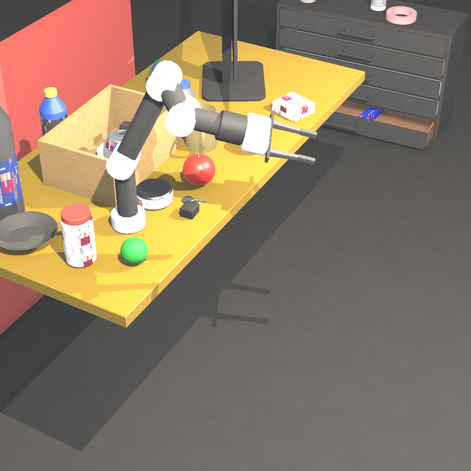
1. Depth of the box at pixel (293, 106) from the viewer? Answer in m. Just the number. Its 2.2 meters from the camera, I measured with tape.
2.2
